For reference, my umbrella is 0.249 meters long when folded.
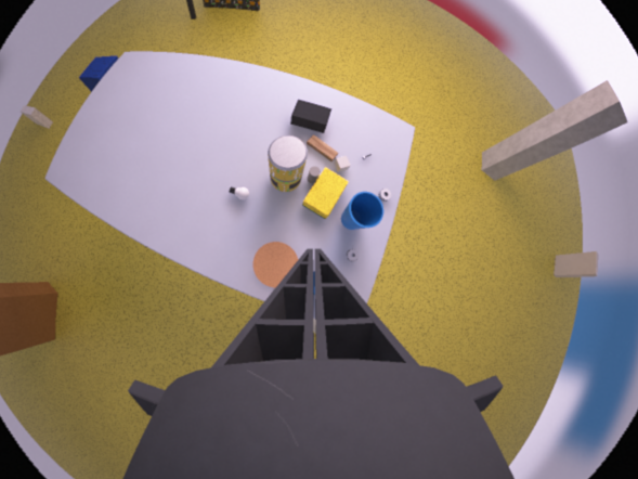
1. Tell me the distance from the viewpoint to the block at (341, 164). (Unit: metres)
Along the camera's viewing axis, the block at (341, 164) is 0.463 meters out.
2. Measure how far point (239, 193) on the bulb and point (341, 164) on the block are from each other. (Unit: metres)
The direct distance between point (239, 193) on the bulb and point (341, 164) on the block works out to 0.219 meters.
